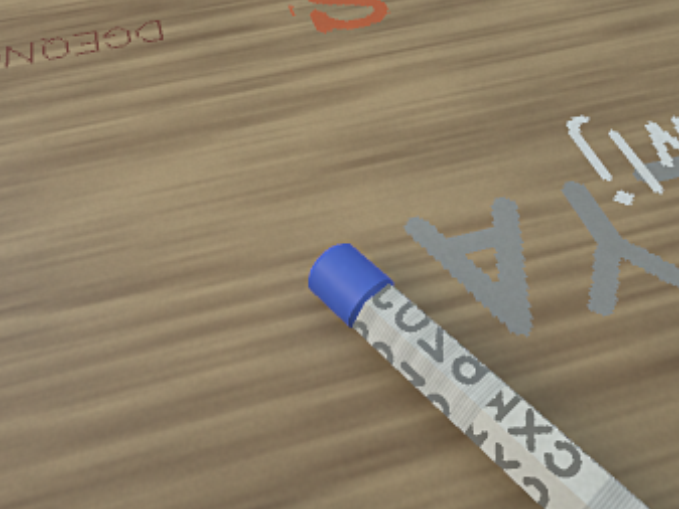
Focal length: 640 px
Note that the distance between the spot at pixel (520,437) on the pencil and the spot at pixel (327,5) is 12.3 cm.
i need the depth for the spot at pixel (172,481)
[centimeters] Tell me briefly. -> 9.6 cm.
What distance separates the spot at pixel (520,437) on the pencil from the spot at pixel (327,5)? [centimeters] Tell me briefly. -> 12.3 cm
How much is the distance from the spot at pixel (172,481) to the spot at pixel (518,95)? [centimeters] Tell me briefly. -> Straight line: 11 cm.
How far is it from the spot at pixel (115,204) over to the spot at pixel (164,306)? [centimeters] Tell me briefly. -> It comes to 2.8 cm.
